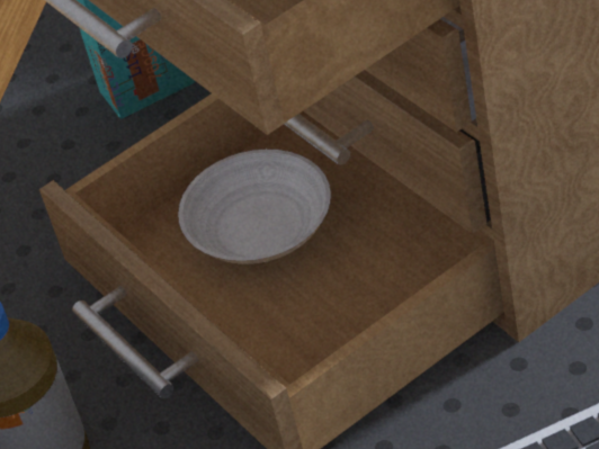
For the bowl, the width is 106 mm.
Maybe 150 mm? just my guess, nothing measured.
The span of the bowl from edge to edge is 106 mm.
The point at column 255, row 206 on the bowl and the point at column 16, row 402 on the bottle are 269 mm apart.
